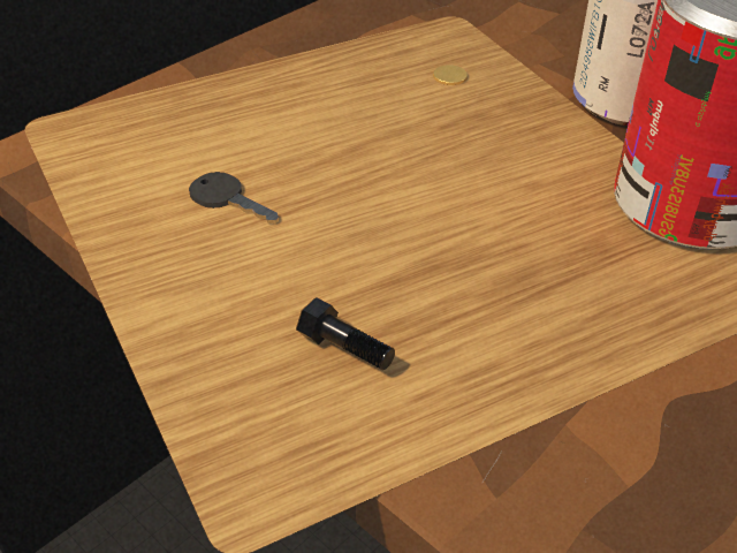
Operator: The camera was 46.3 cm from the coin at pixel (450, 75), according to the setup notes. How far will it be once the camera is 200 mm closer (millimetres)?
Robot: 263 mm
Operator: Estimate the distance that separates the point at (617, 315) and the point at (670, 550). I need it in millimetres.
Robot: 97 mm
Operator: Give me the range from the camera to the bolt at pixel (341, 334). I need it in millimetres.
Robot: 317 mm
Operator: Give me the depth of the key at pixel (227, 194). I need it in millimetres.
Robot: 387 mm
